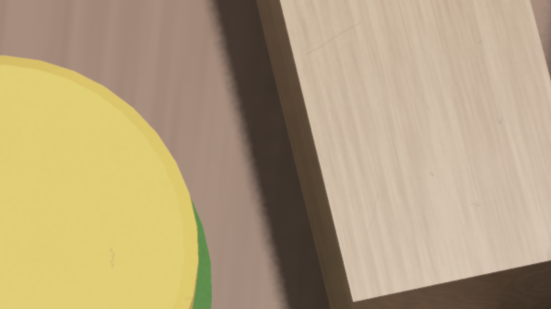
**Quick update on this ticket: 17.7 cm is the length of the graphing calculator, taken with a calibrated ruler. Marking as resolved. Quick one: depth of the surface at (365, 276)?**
79 cm.

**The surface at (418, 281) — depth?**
79 cm.

